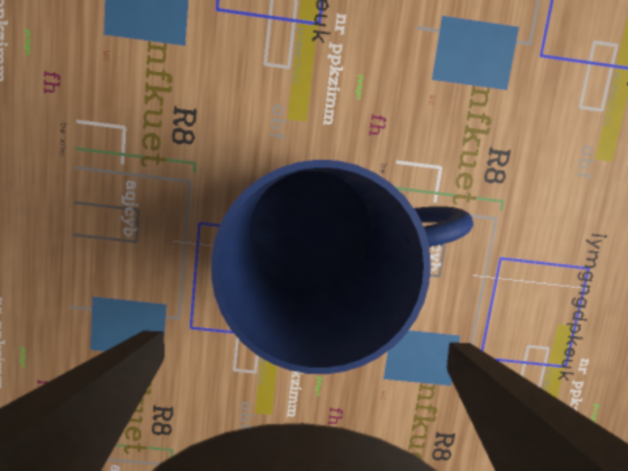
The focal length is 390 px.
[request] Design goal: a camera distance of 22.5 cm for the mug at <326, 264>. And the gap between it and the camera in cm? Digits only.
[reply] 27
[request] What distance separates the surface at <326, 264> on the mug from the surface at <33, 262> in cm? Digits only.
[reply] 20.1
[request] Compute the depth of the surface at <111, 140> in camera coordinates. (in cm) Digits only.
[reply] 25.4
